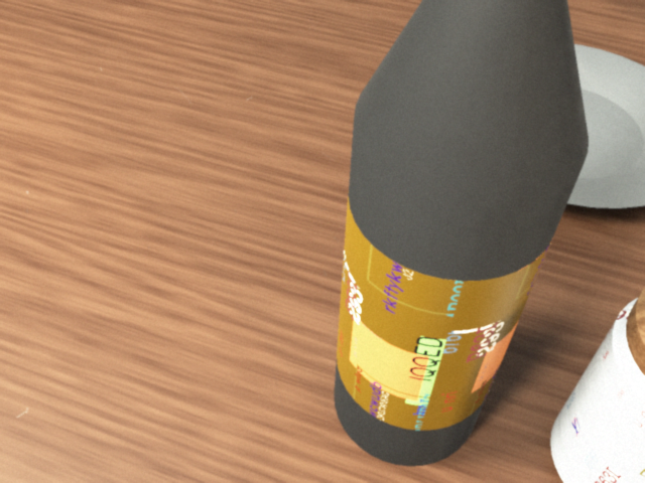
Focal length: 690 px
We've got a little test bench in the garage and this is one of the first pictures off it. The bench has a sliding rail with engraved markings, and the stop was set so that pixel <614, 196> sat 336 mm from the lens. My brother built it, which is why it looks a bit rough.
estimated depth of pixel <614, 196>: 336 mm
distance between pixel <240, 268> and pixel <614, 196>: 184 mm
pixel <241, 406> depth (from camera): 270 mm
